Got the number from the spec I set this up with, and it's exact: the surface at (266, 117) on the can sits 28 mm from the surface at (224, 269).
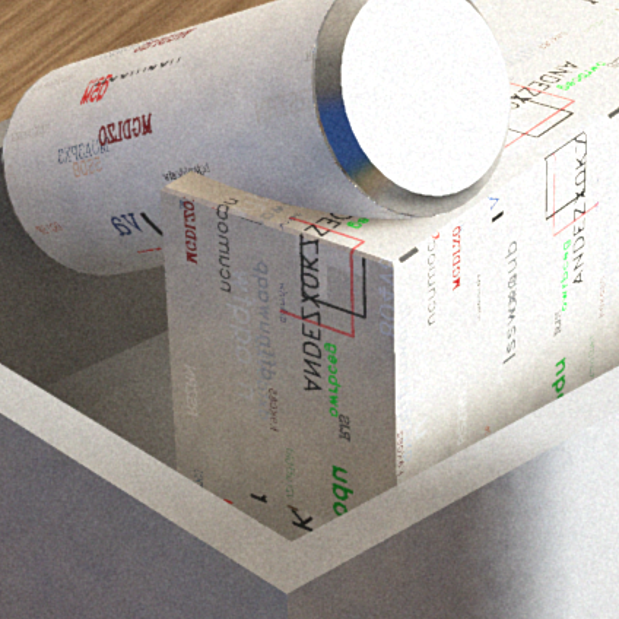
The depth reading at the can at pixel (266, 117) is 415 mm.
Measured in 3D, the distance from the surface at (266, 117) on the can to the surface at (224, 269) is 28 mm.
